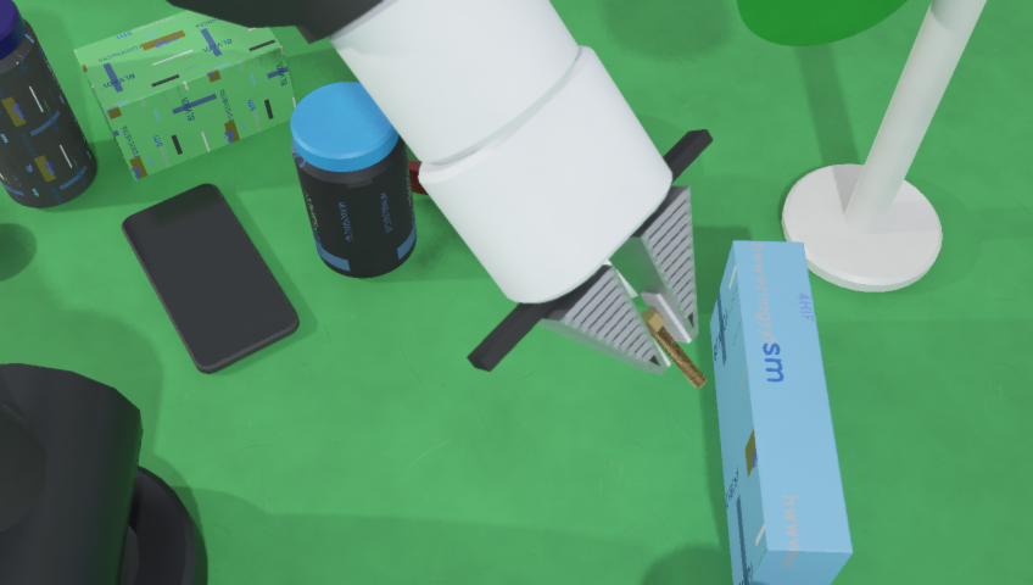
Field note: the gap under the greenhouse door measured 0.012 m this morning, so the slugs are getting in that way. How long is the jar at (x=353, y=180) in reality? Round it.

0.13 m

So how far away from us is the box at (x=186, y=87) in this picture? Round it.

0.71 m

